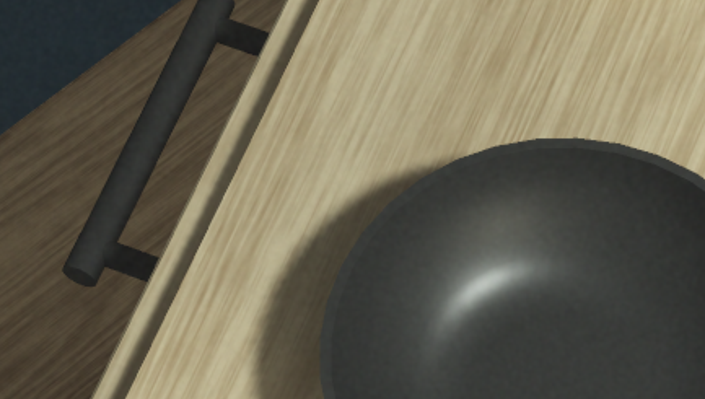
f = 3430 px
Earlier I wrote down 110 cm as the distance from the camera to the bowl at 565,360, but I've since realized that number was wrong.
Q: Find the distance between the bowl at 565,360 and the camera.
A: 92.4 cm
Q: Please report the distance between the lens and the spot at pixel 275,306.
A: 94 cm
